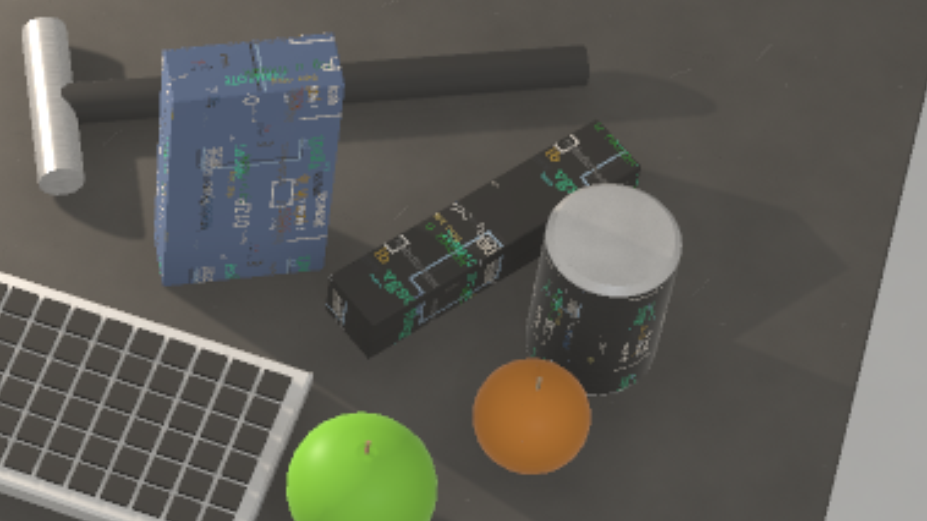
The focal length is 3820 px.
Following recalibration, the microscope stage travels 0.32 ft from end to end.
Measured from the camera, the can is 7 ft away.
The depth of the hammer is 7 ft.
